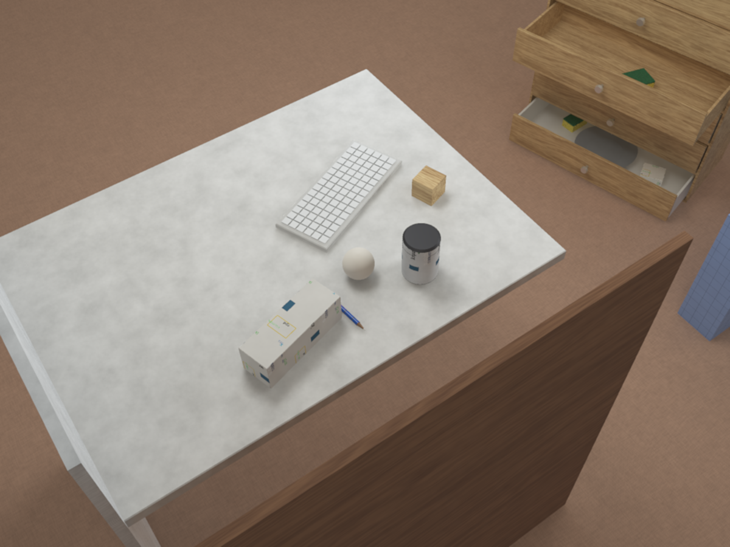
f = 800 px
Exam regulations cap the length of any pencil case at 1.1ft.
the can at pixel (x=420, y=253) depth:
5ft
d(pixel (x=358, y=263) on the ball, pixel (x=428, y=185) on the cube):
0.8ft
